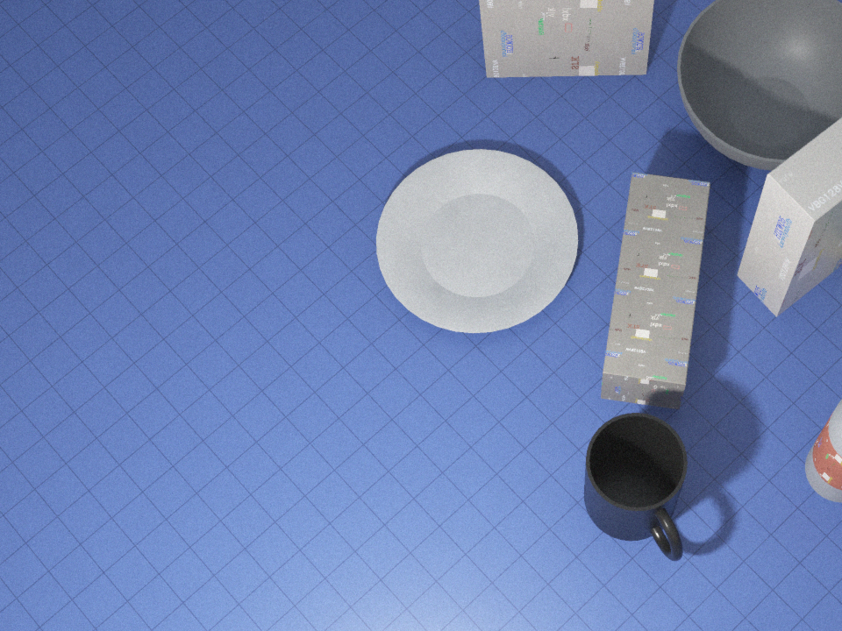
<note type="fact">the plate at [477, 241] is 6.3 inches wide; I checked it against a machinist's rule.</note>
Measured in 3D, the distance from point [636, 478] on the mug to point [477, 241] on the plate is 9.1 inches.
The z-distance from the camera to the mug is 40.7 inches.
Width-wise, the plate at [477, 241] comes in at 6.3 inches.
